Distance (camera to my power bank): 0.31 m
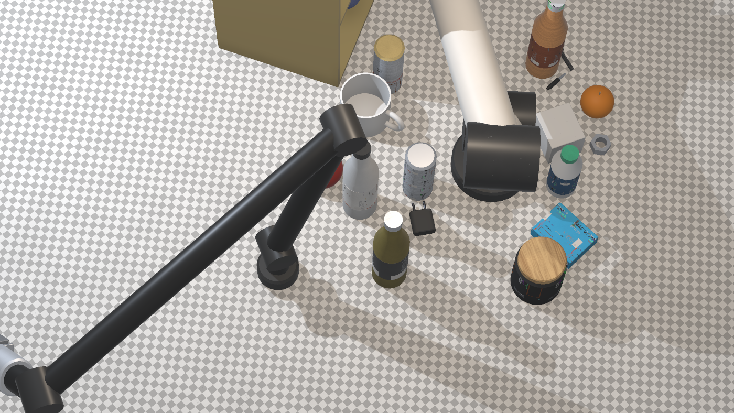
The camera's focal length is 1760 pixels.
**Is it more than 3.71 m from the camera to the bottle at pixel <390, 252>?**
Nope

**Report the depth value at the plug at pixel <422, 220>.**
3.03 m

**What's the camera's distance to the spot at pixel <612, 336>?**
2.98 m

